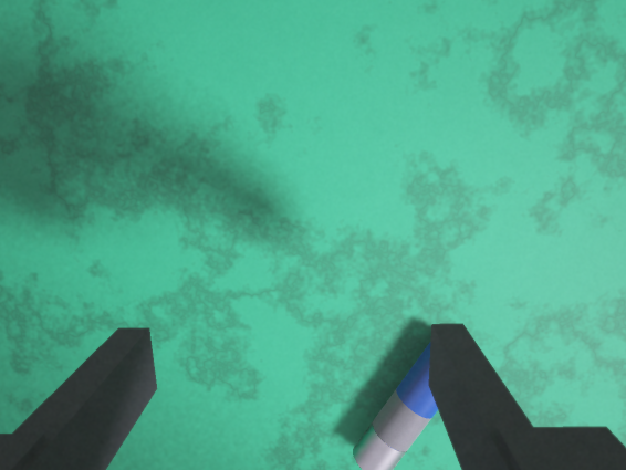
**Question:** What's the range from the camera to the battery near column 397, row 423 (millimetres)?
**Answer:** roughly 181 mm

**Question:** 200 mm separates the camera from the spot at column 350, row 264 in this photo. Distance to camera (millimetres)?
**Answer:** 200 mm

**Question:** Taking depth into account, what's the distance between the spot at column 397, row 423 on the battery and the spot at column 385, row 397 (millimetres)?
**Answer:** roughly 19 mm

